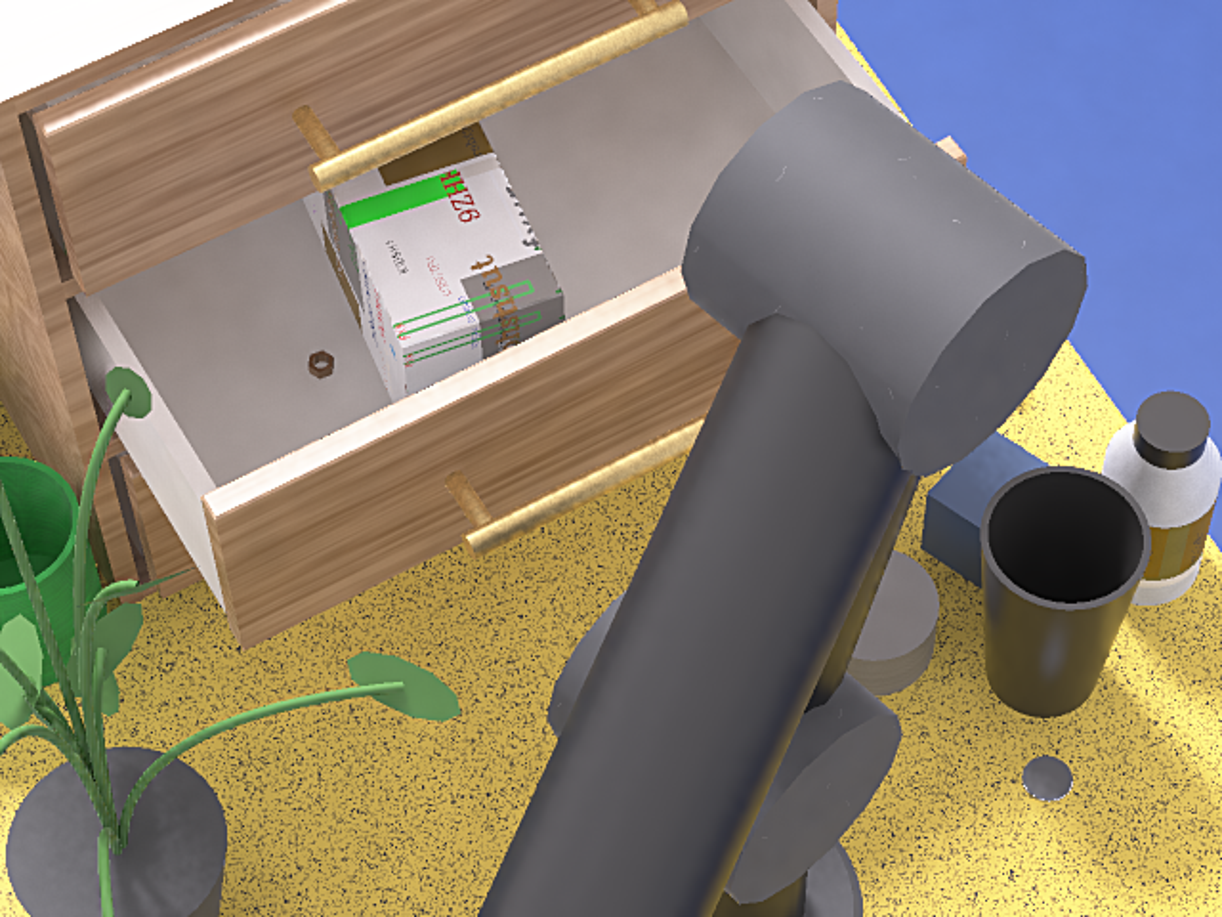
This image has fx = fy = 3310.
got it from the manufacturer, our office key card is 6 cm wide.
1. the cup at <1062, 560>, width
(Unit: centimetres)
6
